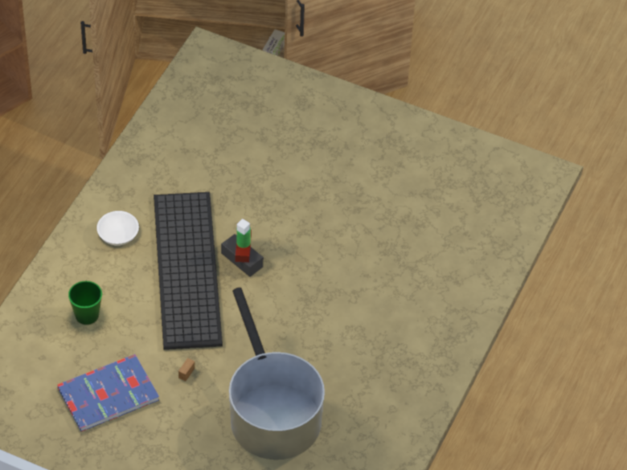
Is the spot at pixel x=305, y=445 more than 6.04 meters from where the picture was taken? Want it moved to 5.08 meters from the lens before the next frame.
no
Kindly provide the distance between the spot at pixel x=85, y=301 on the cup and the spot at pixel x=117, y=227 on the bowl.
That's roughly 0.23 meters.
